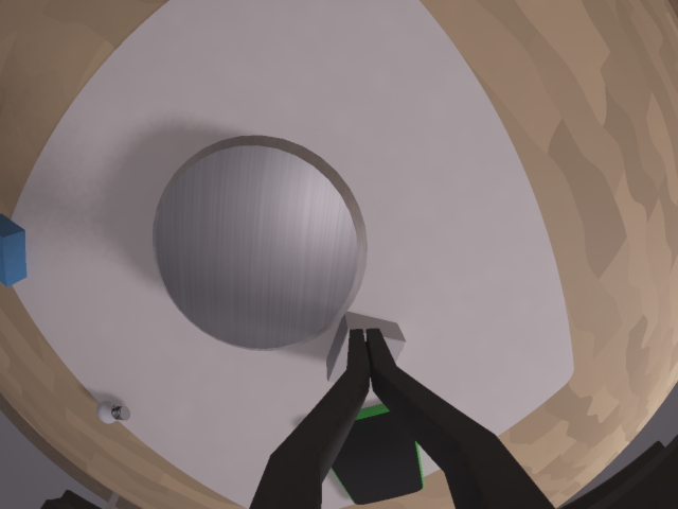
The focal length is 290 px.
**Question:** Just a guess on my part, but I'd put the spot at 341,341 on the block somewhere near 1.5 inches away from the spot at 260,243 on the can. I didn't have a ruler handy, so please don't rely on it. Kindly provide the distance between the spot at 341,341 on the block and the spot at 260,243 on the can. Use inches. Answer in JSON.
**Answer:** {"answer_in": 2.5}

